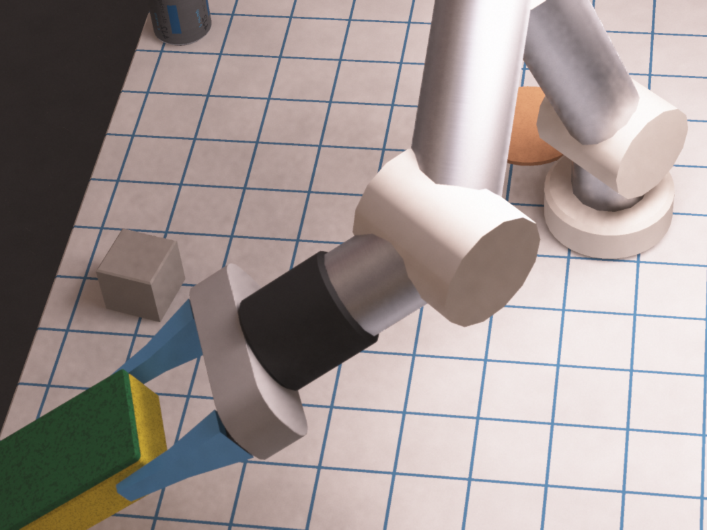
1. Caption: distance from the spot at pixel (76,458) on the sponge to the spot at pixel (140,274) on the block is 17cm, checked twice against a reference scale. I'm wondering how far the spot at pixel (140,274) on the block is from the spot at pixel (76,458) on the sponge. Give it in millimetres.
170 mm
